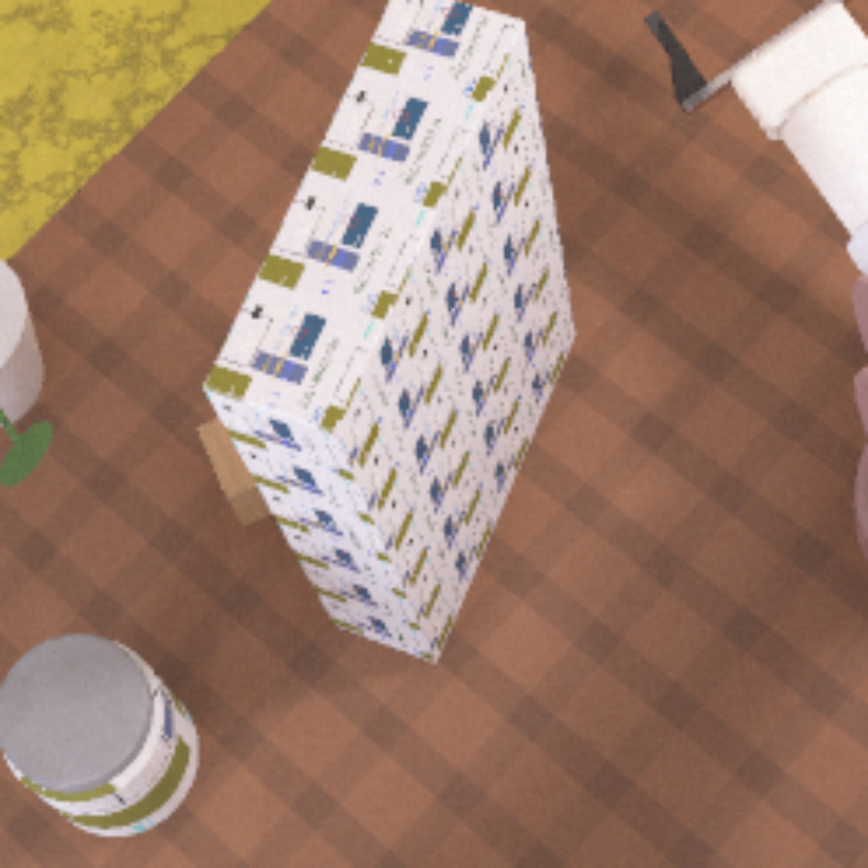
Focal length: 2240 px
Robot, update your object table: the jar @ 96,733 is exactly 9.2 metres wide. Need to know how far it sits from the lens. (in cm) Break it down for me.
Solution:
9.2 metres can't be right, so I'll go by the picture.
Real size ≈ 7.7 cm
Edges: (38, 792), (154, 676)
Apparent size = √((154 - 38)² + (792 - 676)²) = 164 px
Depth = focal length × real size / apparent size = 2240 × 7.7 / 164 = 105.2 cm
